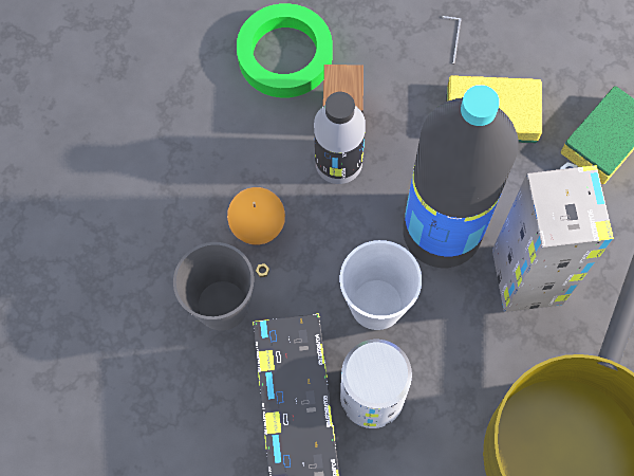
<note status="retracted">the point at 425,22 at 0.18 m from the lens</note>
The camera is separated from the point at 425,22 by 1.24 m.
